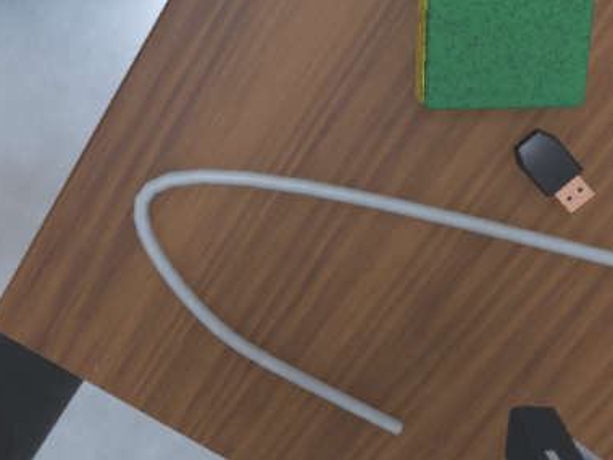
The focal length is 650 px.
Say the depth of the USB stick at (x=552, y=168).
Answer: About 25.5 cm.
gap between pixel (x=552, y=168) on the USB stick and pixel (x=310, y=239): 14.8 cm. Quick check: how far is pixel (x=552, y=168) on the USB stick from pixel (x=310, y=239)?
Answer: Straight line: 14.8 cm.
